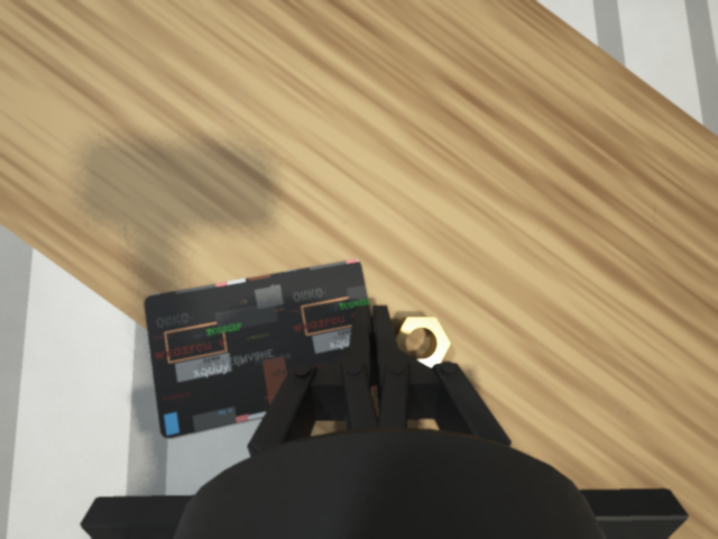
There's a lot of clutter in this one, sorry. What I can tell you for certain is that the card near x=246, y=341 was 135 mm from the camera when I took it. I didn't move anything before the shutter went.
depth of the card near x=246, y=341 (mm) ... 135
